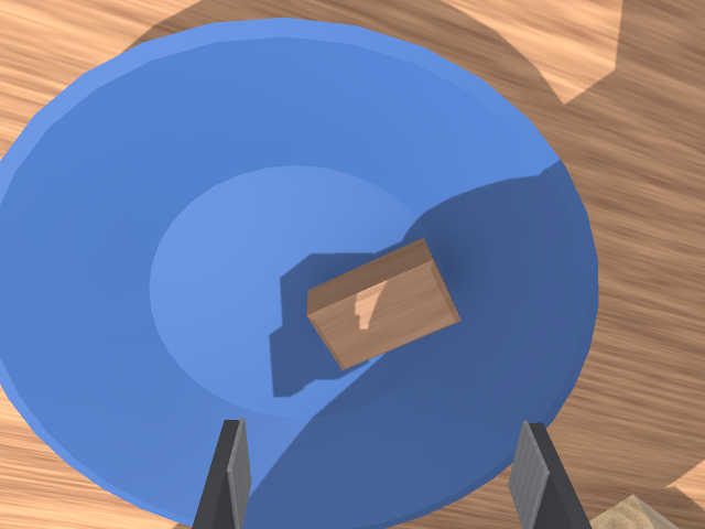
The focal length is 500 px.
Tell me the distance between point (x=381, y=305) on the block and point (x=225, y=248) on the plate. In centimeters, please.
4.2
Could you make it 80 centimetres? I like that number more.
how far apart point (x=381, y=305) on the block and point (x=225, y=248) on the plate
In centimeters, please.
4.2
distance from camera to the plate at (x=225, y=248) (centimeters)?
12.5
